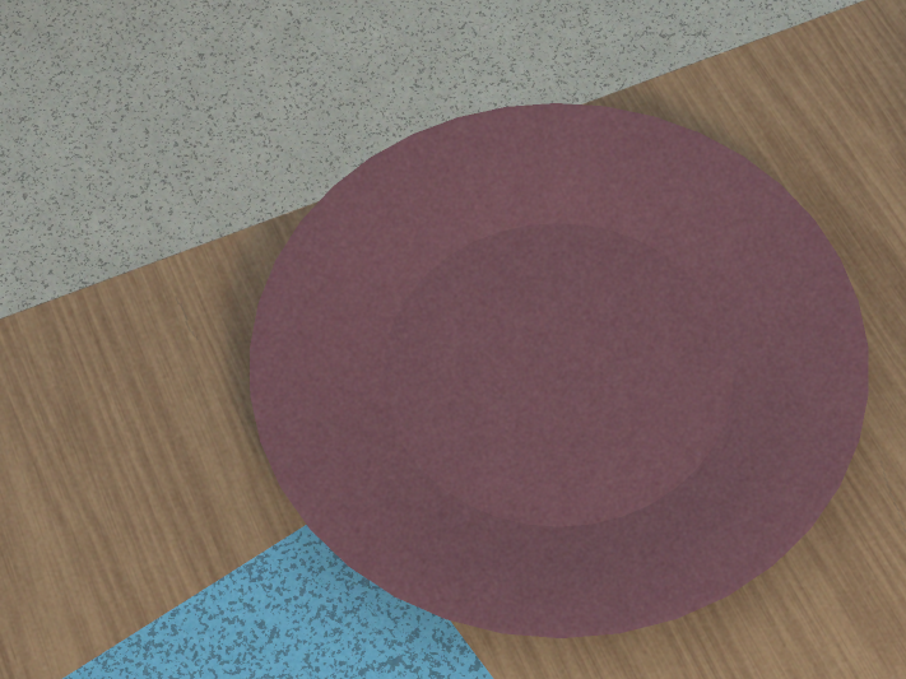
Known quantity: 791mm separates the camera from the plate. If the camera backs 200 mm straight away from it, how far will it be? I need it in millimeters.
991 mm

